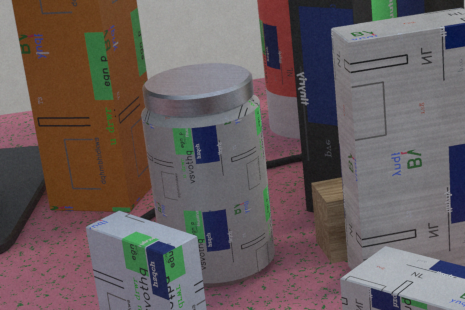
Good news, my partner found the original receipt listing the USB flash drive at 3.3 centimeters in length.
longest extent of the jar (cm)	15.2
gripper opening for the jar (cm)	7.7
